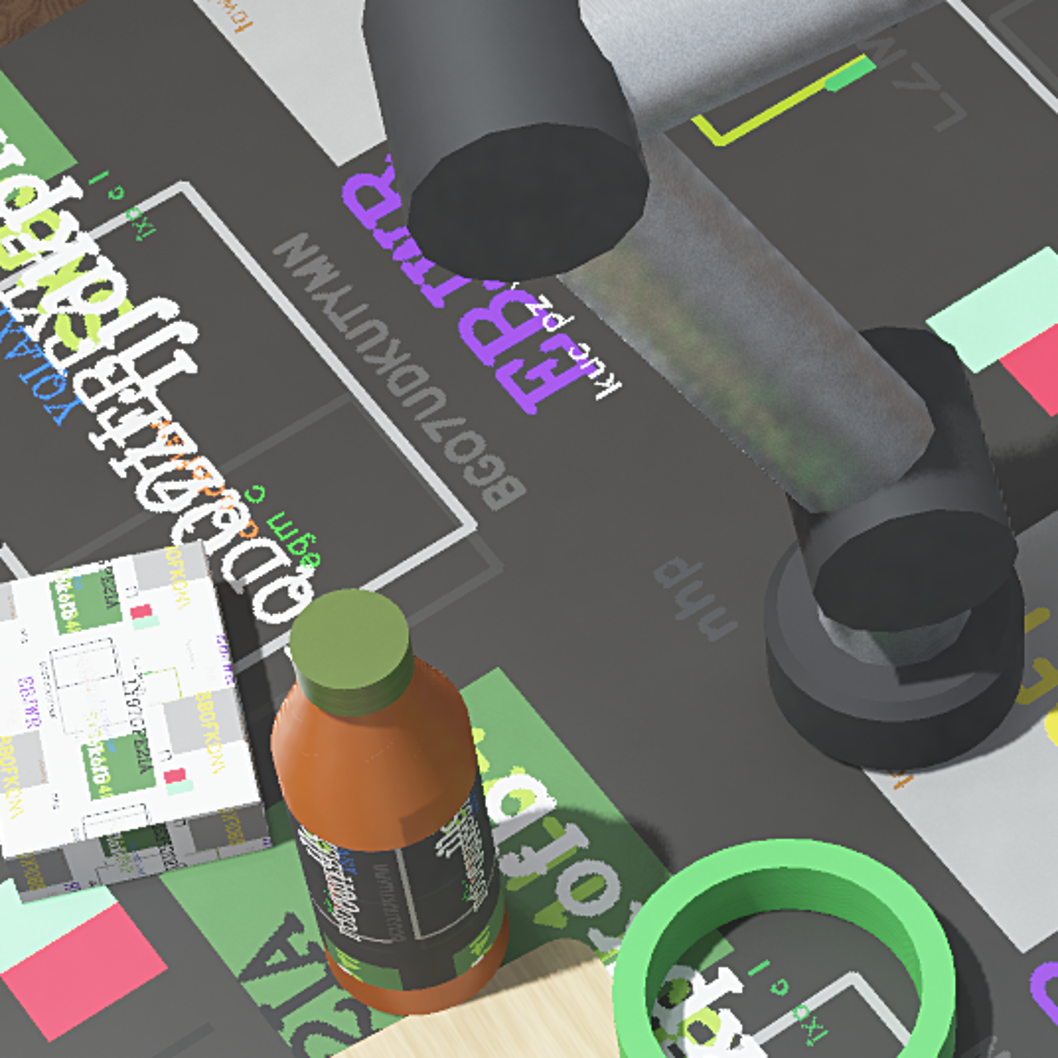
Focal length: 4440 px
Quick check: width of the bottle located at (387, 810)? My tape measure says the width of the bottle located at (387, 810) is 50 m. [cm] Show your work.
50 m can't be right, so I'll go by the picture.
Distance from the camera ≈ 115.7 cm
Opposite edges: (290, 820), (479, 782)
Size in pixels = √((479 - 290)² + (820 - 782)²) = 193 px
Real size = distance from the camera · size in pixels / focal length = 115.7 · 193 / 4440 = 5.0 cm
